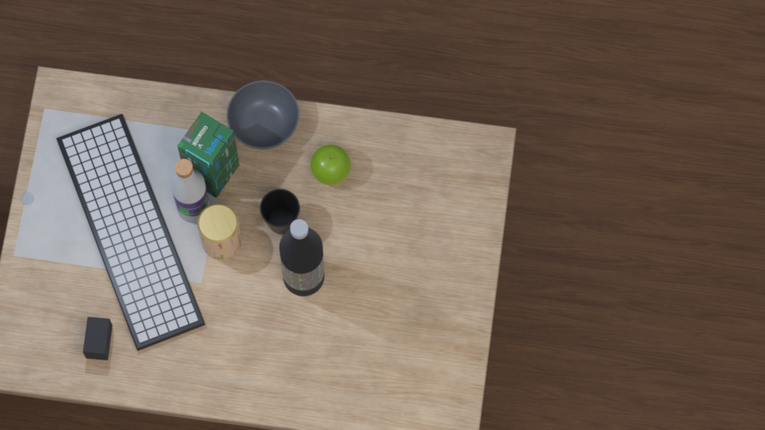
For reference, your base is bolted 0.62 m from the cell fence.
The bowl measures 0.13 m across.
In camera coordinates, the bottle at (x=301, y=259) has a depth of 3.69 m.
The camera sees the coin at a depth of 3.94 m.
